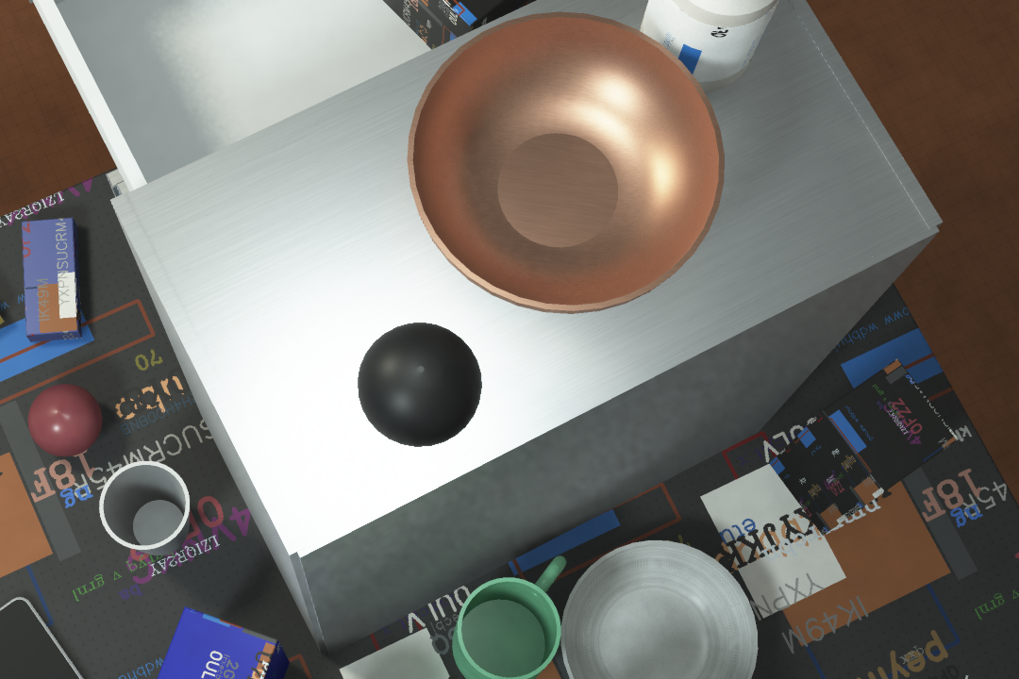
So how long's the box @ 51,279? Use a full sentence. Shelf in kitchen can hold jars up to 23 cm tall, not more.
The true length of the box @ 51,279, not its pixel size, is 10 cm.
